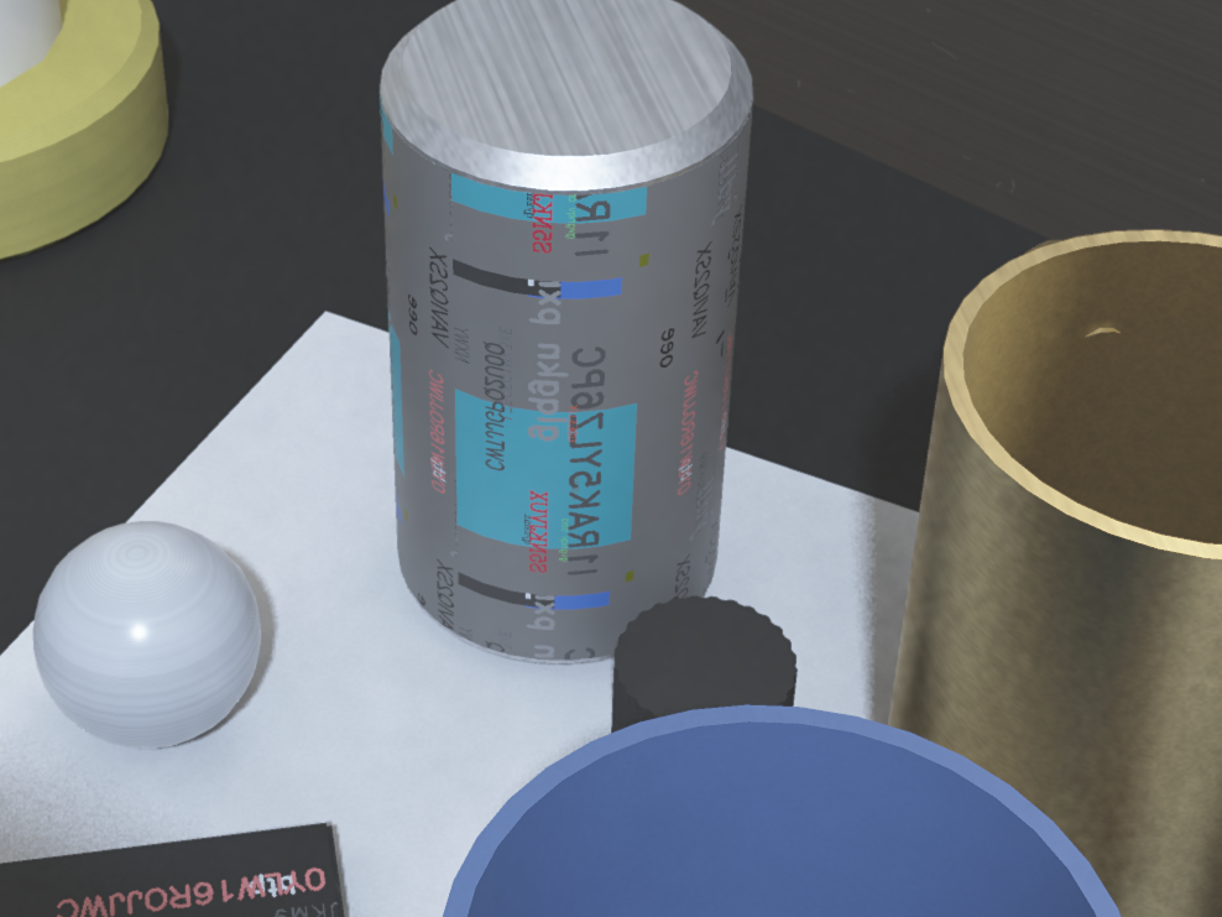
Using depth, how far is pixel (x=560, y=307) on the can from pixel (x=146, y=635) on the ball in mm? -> 97mm
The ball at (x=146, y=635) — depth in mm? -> 439mm
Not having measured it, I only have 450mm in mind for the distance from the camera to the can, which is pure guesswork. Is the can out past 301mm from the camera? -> yes
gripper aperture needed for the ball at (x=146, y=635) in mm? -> 42mm
